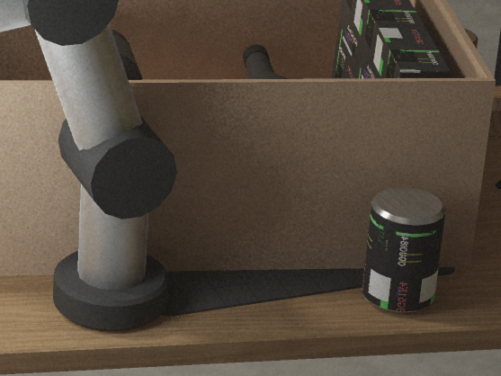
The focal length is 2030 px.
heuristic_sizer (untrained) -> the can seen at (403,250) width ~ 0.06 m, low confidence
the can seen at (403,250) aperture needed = 0.07 m
